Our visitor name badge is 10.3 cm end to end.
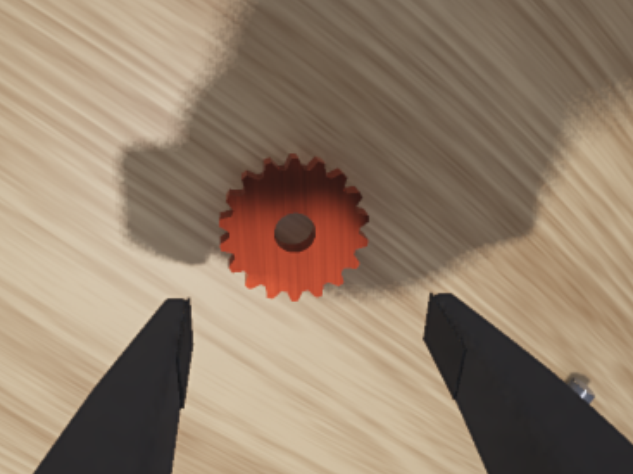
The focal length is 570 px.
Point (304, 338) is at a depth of 20.8 cm.
